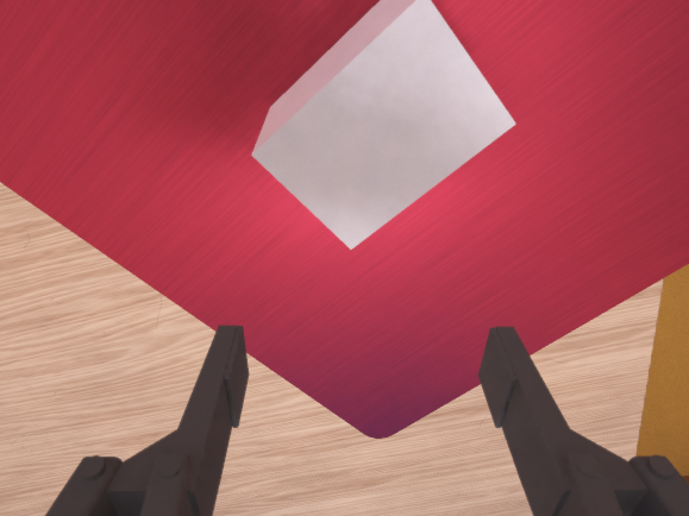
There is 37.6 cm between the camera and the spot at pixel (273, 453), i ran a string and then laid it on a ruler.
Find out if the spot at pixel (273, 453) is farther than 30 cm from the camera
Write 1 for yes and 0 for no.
1
